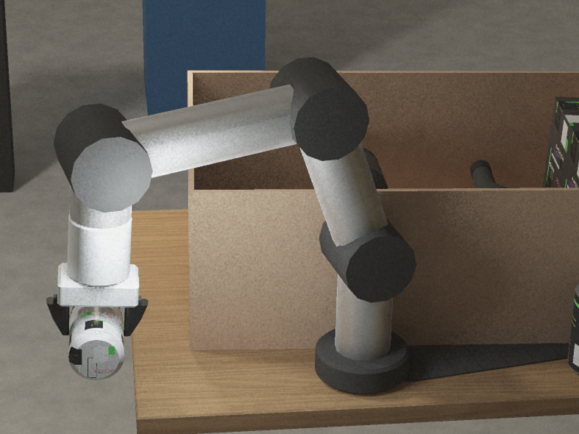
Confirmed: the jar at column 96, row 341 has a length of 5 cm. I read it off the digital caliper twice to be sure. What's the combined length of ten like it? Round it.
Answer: 50 cm.
